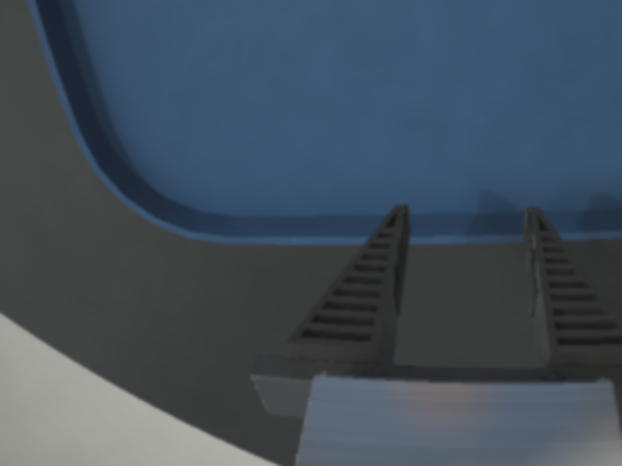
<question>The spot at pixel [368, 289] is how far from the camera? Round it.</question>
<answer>around 13 cm</answer>
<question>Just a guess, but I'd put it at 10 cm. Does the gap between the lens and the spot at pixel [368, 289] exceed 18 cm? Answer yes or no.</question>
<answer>no</answer>
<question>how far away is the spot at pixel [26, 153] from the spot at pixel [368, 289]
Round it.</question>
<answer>around 17 cm</answer>
